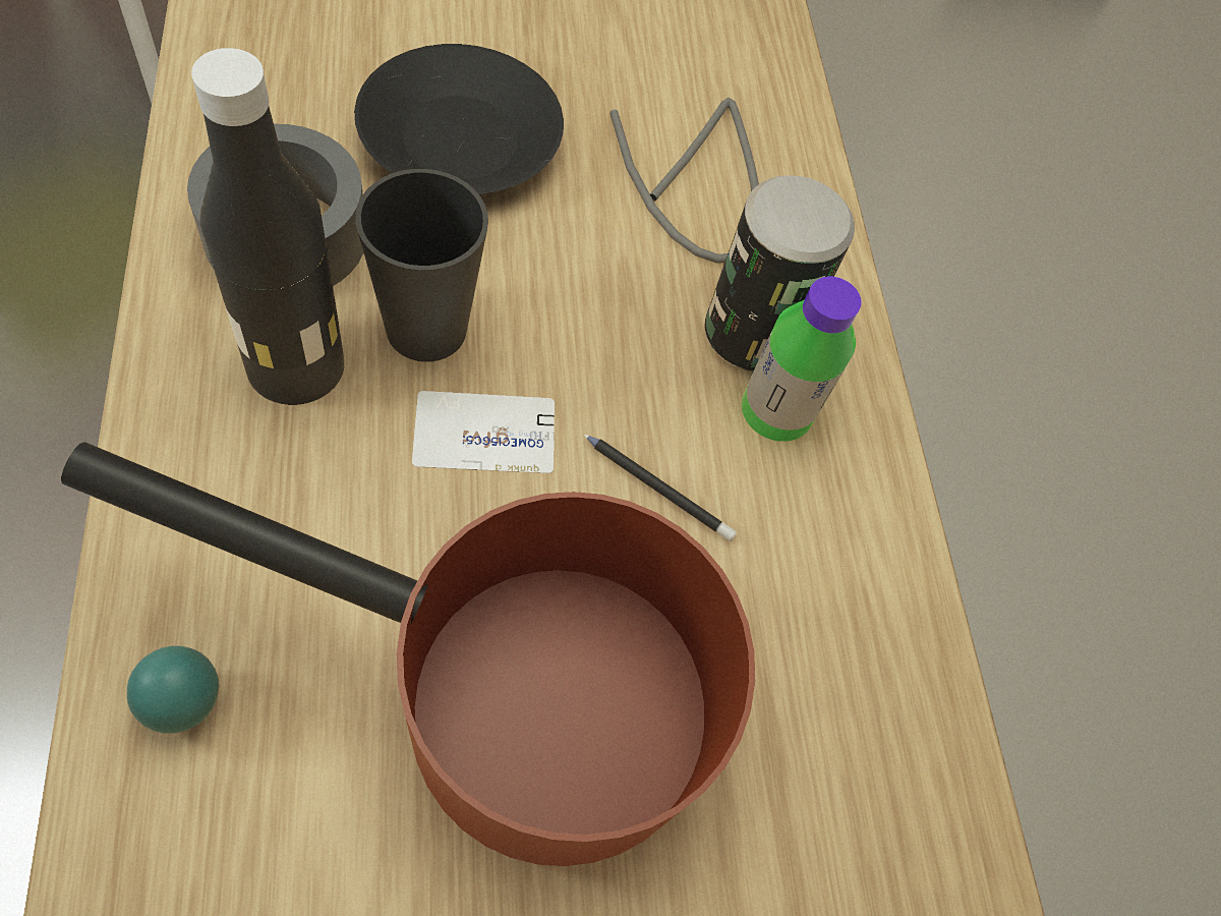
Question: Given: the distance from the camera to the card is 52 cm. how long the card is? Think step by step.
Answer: Depth ≈ 52.0 cm (from the question)
Endpoints: (415, 428), (553, 435)
Span in pixels = √((553 - 415)² + (435 - 428)²) = 138 px
Focal length ≈ 1060 px
Real span = depth · span in pixels / focal length = 52.0 · 138 / 1060 = 6.8 cm
